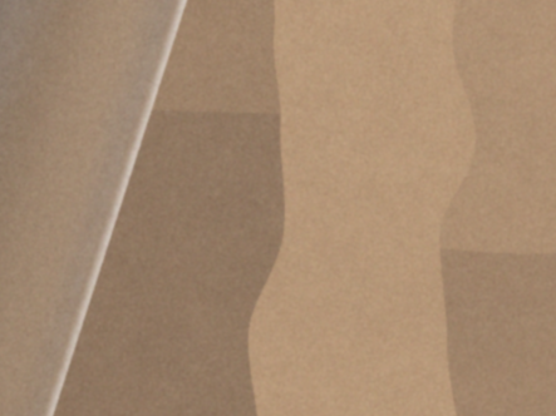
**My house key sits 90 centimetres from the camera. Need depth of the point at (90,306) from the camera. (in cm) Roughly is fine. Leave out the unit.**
113

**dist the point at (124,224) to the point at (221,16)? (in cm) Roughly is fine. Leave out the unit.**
12

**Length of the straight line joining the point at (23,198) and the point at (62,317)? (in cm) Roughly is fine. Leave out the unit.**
3

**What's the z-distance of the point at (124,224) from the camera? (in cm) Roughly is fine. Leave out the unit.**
117

